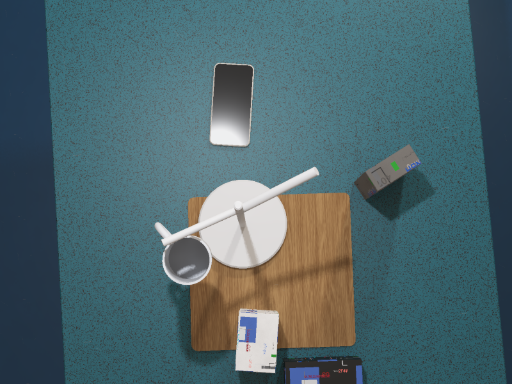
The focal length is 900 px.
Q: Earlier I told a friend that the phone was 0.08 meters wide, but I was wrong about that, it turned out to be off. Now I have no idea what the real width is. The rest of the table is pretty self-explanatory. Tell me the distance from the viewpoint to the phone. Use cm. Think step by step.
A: Physical size ~ 7.2 cm
Edges: (212, 103), (251, 106)
Size in the image = sqrt((251 - 212)**2 + (106 - 103)**2) = 39 px
Depth = focal length * physical size / size in the image = 900 * 7.2 / 39 = 166.2 cm
